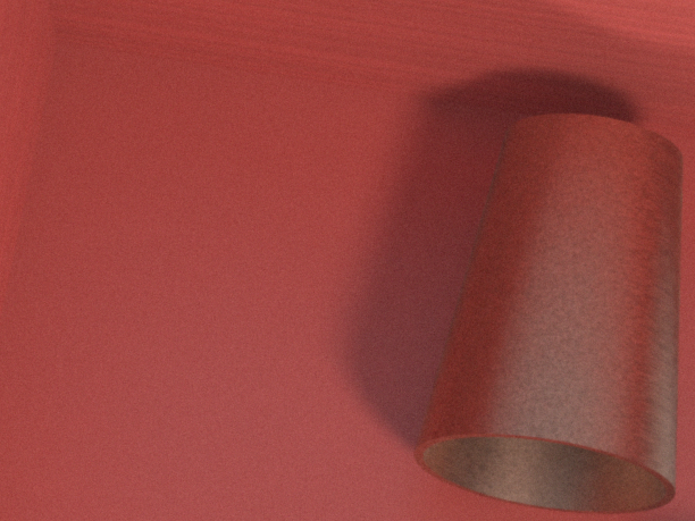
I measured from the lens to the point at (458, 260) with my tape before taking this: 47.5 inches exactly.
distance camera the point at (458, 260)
47.5 inches
